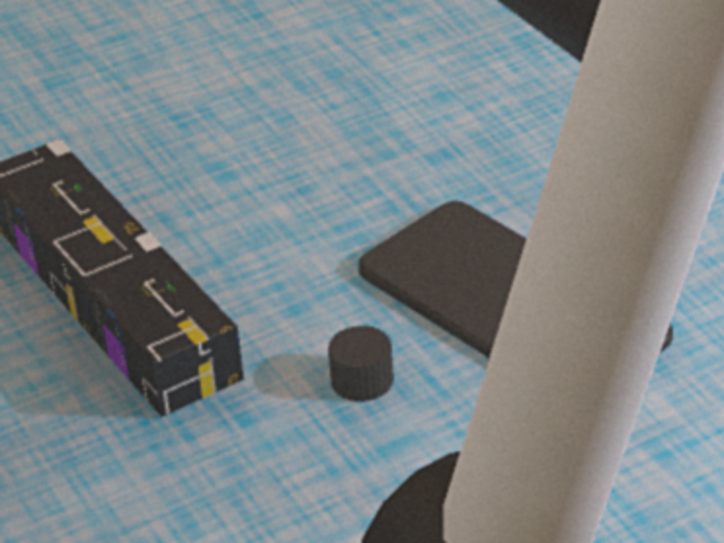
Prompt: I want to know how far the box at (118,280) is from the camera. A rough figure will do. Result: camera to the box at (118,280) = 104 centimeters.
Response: Depth: 104 centimeters.

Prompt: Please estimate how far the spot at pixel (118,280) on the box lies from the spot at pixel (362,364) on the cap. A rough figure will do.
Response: 12 centimeters

